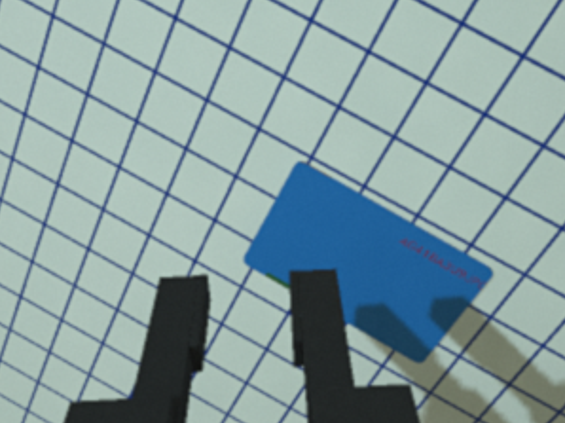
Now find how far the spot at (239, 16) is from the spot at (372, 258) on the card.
10.5 cm
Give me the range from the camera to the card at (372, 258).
23.6 cm
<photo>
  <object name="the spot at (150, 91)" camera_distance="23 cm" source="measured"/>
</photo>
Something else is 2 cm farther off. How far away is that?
25 cm
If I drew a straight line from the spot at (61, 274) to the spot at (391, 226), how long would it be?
15.5 cm
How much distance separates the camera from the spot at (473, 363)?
24.5 cm
